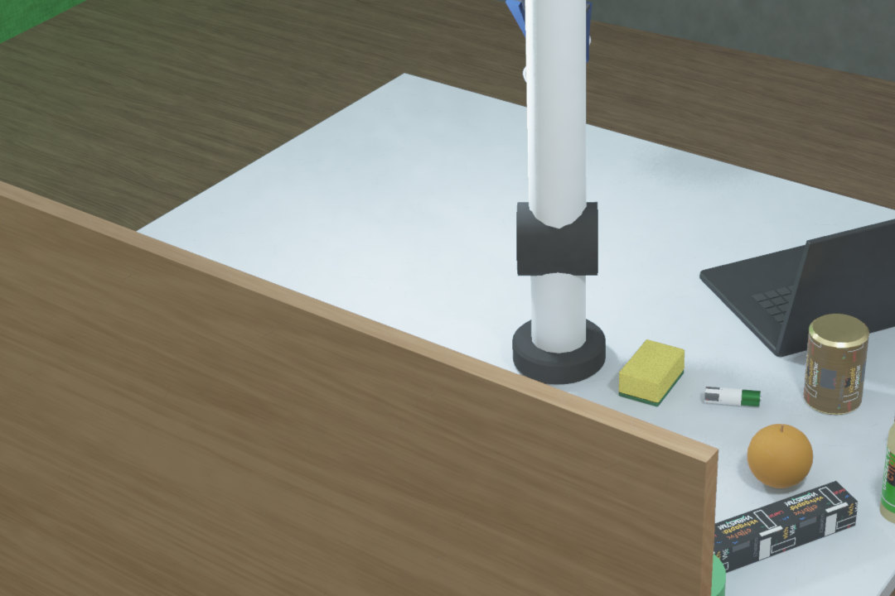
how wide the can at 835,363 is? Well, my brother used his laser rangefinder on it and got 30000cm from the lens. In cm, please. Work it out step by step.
30000cm can't be right, so I'll go by the picture.
Depth ≈ 208.4 cm
Endpoints: (806, 361), (865, 367)
Size in pixels = sqrt((865 - 806)^2 + (367 - 361)^2) = 59 px
Focal length ≈ 1670 px
True size = depth * size in pixels / focal length = 208.4 * 59 / 1670 = 7.4 cm
